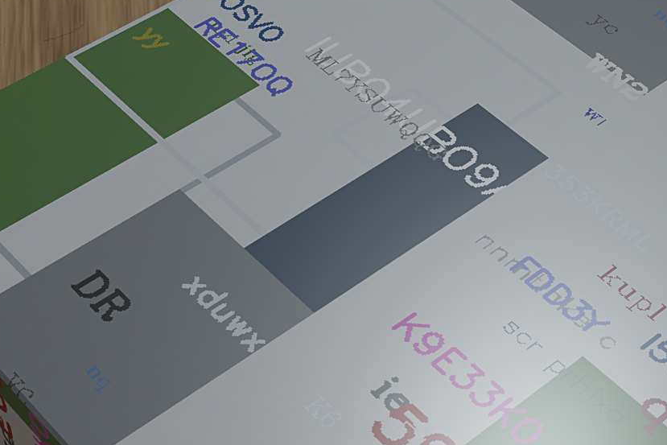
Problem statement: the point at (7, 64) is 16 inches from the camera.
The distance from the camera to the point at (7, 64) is 16 inches.
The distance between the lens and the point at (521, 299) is 12 inches.
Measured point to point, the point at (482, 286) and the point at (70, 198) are 3 inches apart.
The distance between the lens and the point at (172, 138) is 13 inches.
